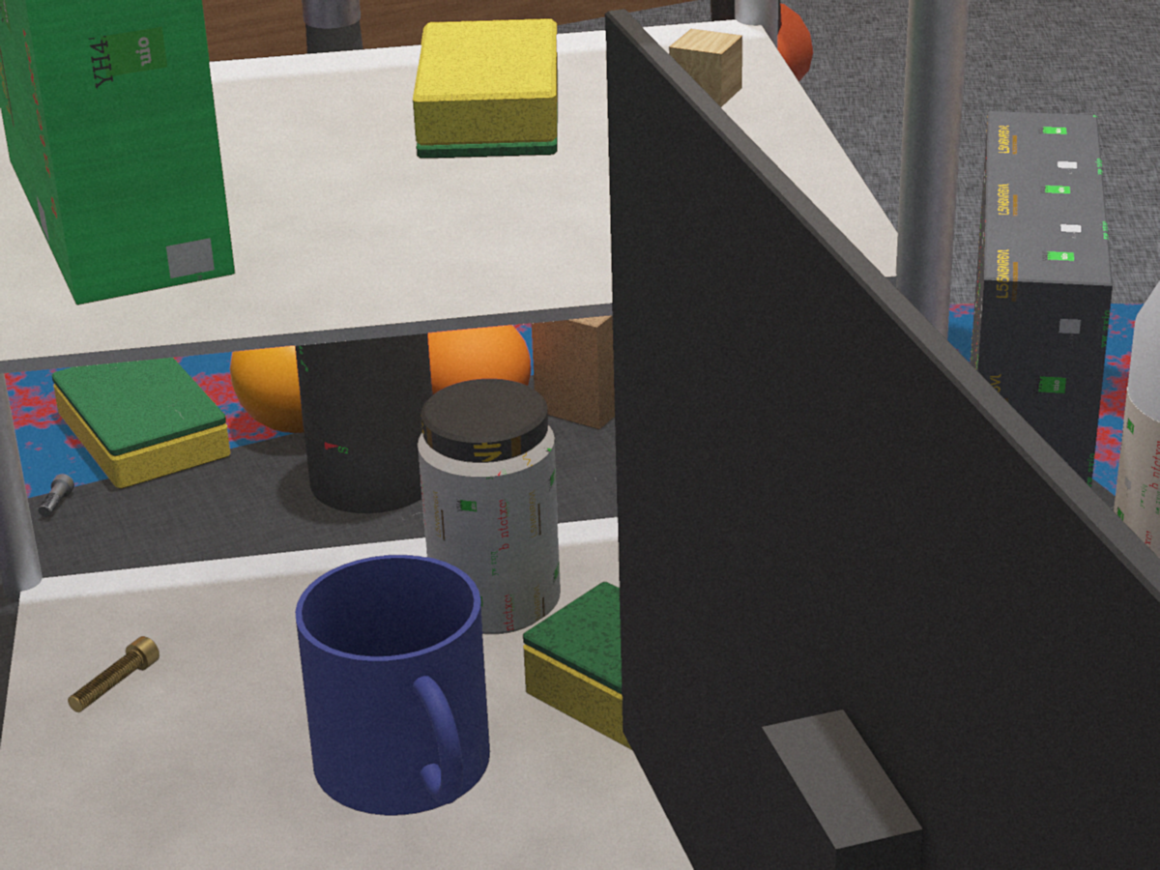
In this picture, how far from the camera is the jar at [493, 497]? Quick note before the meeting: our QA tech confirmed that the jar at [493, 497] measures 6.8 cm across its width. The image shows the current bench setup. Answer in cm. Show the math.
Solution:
Actual span ≈ 6.8 cm (from the question)
Endpoints: (424, 511), (556, 501)
Apparent span = √((556 - 424)² + (511 - 501)²) = 132 px
Focal length ≈ 2160 px
Depth = focal length · actual span / apparent span = 2160 · 6.8 / 132 = 111.3 cm
